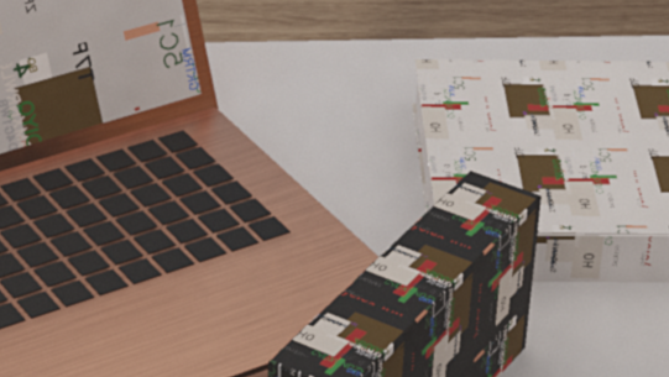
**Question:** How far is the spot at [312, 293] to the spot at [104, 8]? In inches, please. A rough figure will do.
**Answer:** 8 in

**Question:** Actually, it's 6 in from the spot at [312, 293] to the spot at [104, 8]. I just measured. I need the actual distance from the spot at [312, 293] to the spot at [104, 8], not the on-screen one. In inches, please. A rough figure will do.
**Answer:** 6 in

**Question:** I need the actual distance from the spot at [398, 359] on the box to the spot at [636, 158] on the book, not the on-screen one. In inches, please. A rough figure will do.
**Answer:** 8 in

